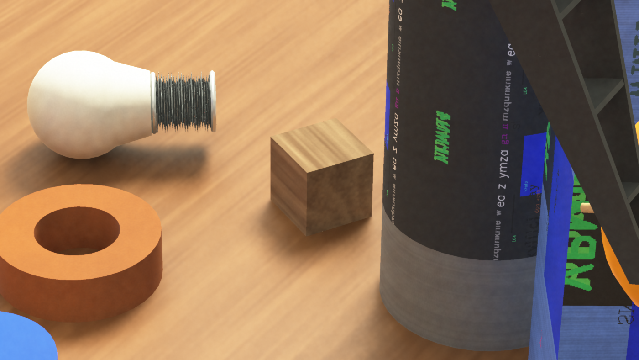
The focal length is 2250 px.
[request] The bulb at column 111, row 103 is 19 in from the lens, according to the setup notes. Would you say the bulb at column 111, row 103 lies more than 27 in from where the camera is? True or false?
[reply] False.
